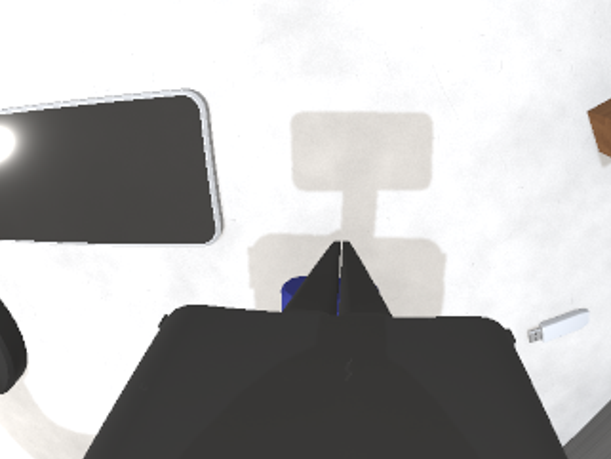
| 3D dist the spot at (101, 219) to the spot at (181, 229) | 4 cm |
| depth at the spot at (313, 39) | 17 cm |
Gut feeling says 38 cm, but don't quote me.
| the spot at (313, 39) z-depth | 17 cm |
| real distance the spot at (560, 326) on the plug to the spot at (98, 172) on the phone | 24 cm |
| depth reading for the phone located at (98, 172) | 19 cm |
